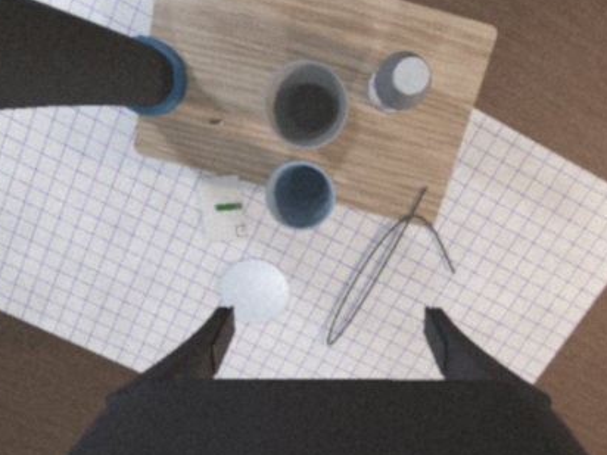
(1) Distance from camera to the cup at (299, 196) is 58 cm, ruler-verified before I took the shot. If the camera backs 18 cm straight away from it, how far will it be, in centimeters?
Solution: 76 cm
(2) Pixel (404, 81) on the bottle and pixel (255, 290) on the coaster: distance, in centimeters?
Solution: about 38.7 cm
